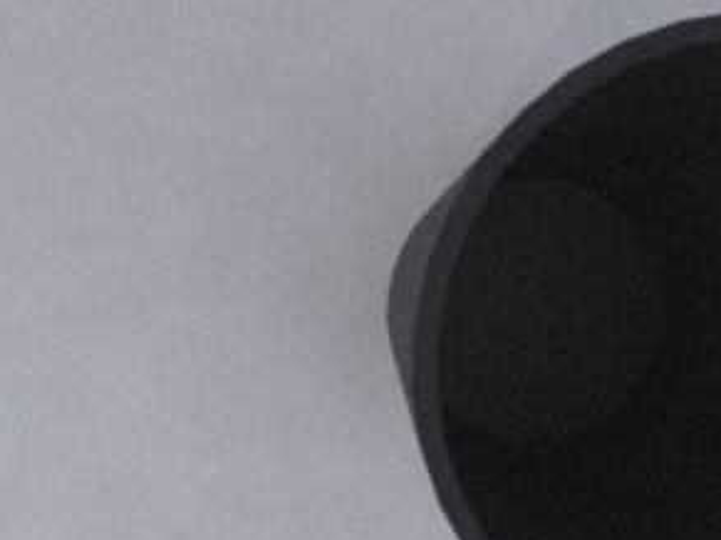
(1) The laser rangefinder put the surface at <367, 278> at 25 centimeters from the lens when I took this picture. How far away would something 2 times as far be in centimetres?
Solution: 50 cm
